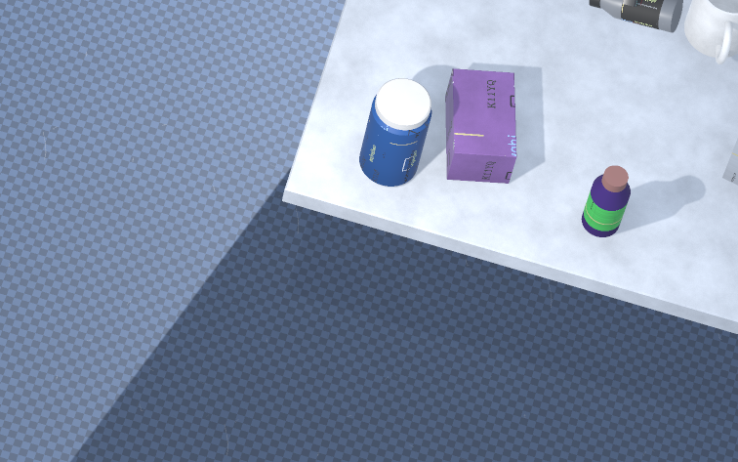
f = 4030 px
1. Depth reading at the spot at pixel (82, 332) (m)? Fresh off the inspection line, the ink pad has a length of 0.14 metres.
Around 5.7 metres.
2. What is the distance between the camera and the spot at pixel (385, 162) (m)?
It's 4.8 metres away.
